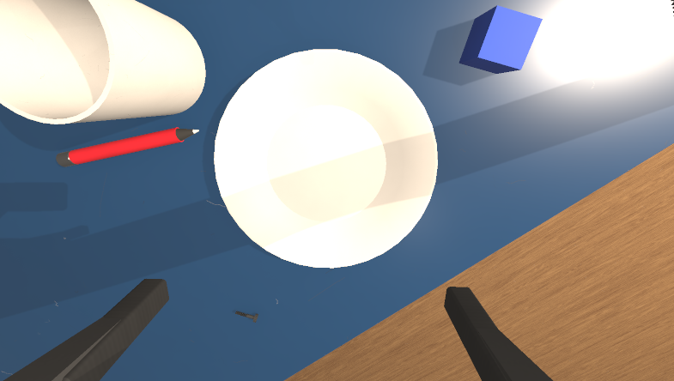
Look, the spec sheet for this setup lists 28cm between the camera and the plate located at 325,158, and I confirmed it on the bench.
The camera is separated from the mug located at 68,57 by 21cm.
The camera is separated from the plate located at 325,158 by 28cm.
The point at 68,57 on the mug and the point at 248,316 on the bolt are 30cm apart.
